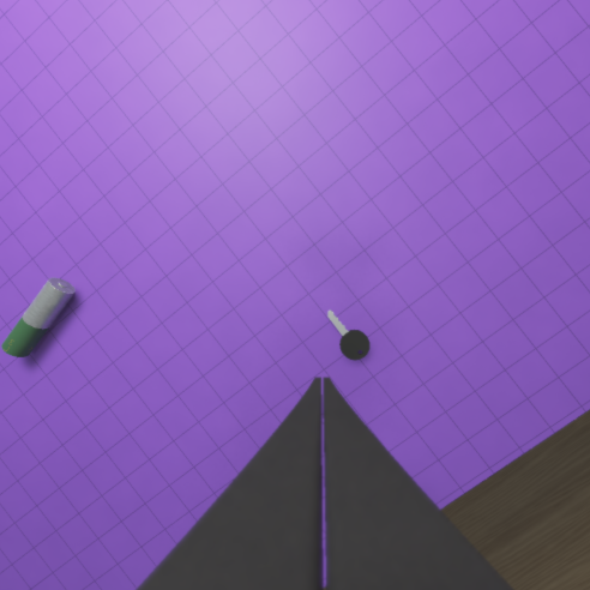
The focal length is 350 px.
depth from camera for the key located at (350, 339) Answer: 280 mm
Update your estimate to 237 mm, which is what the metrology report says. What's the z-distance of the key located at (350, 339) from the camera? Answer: 237 mm
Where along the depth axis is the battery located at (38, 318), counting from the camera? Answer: 248 mm
